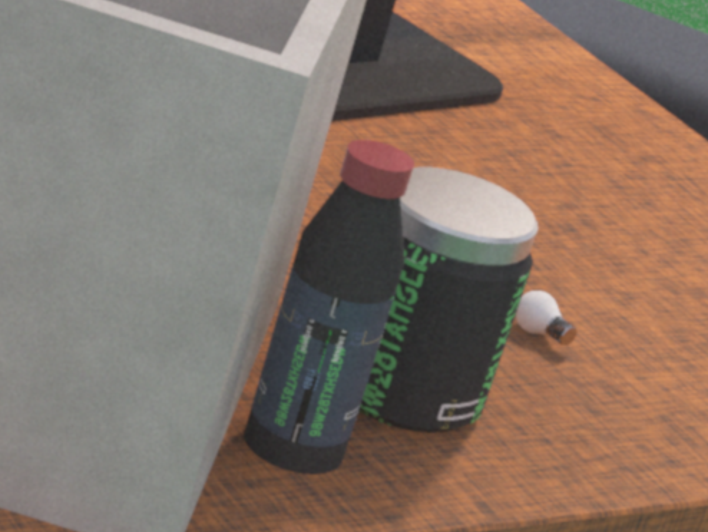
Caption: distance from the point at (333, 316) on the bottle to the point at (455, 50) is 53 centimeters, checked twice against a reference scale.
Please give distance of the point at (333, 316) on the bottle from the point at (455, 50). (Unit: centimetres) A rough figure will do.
53 centimeters
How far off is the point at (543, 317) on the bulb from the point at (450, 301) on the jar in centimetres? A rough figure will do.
15 centimeters
